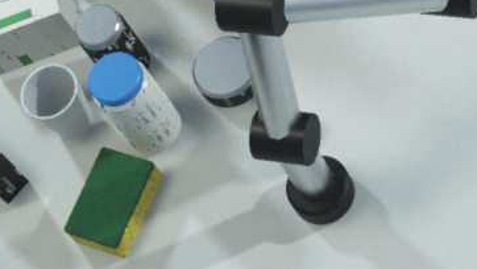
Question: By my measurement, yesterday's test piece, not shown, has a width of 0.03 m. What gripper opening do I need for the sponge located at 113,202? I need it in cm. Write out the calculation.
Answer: Distance: about 226.1 cm
Endpoints: (83, 188), (144, 215)
Span in the image = sqrt((144 - 83)^2 + (215 - 188)^2) = 67 px
Focal length: about 1880 px
Real span = distance * span in the image / focal length = 226.1 * 67 / 1880 = 8.1 cm
